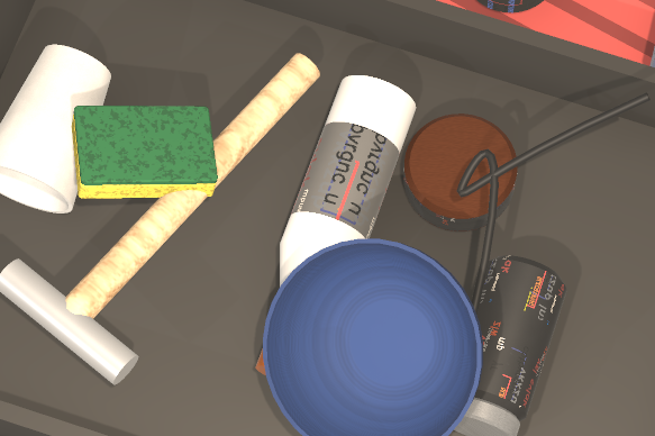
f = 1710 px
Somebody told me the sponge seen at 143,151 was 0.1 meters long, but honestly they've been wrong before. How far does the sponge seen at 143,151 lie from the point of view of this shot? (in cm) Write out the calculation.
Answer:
True size: about 9.9 cm
Edges: (75, 152), (214, 149)
Apparent size = sqrt((214 - 75)^2 + (152 - 149)^2) = 139 px
Depth = focal length * true size / apparent size = 1710 * 9.9 / 139 = 121.8 cm
